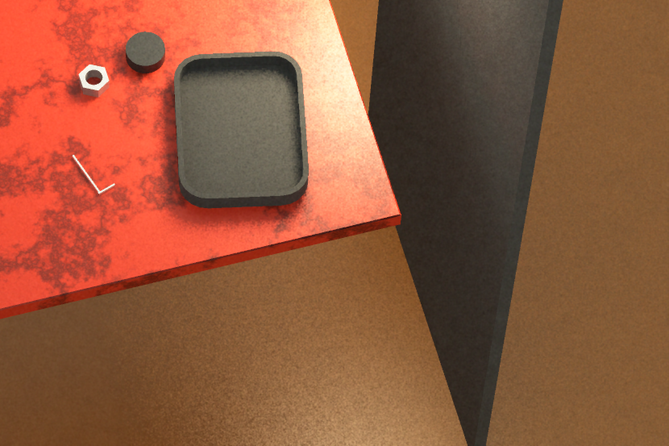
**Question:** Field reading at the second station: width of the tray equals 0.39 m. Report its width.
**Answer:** 0.39 m.

